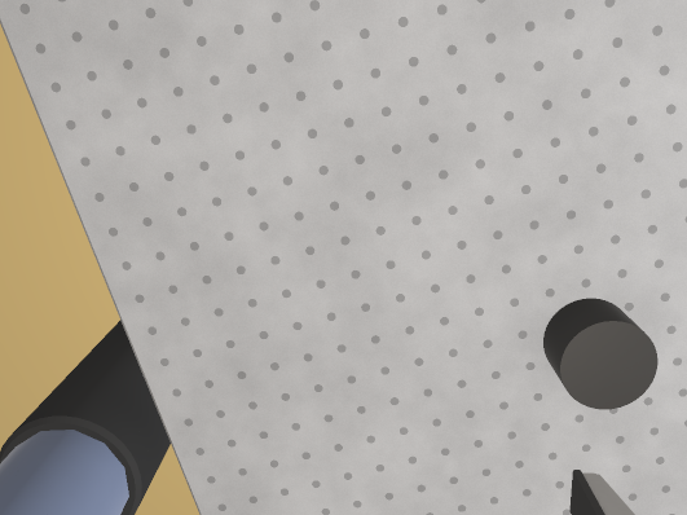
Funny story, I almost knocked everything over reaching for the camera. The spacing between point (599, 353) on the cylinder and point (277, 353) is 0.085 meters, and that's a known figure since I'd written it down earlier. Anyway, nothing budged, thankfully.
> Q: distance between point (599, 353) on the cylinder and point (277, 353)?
0.085 meters
